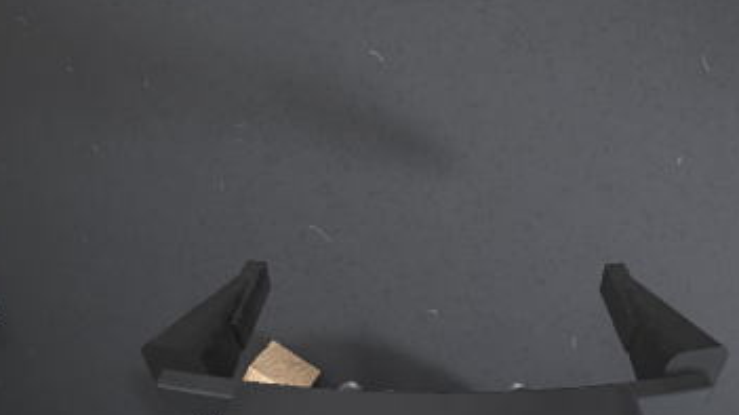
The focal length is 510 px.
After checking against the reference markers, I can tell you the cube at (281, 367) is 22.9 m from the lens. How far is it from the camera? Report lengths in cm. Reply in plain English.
I think there's been a mix-up: it looks like 22.9 cm, not 22.9 m.

